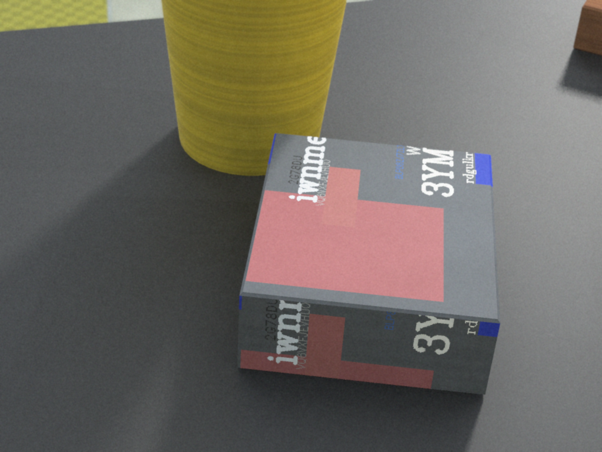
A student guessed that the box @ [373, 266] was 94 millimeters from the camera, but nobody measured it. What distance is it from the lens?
337 millimeters
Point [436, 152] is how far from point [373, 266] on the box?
65 millimeters
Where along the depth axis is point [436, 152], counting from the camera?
386 millimeters
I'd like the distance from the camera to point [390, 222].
354 millimeters
